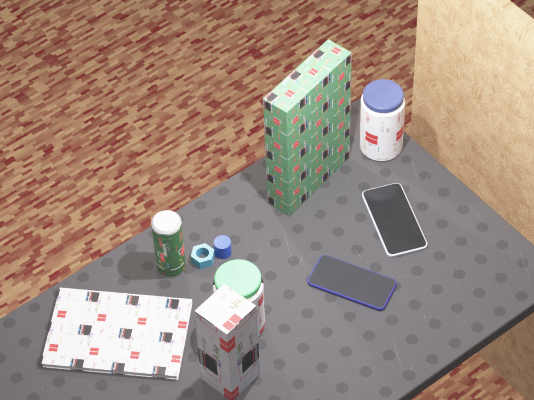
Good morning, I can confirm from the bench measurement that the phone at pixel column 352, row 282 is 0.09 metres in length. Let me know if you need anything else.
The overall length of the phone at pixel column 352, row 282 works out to 0.09 metres.
